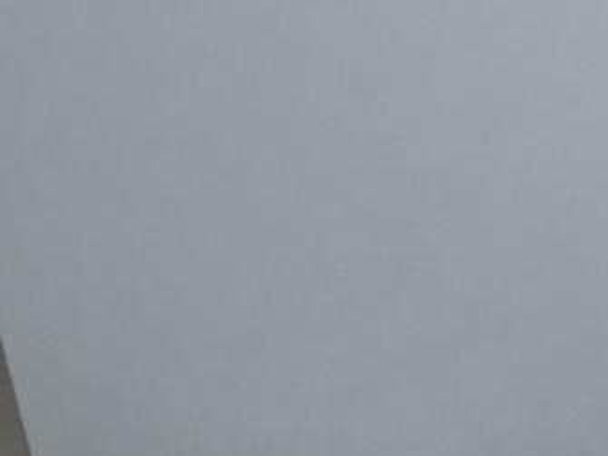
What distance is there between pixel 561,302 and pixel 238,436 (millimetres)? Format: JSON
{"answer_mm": 151}
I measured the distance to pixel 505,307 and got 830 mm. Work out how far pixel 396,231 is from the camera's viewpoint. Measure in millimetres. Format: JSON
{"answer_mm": 800}
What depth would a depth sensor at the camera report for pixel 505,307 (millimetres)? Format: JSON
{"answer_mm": 830}
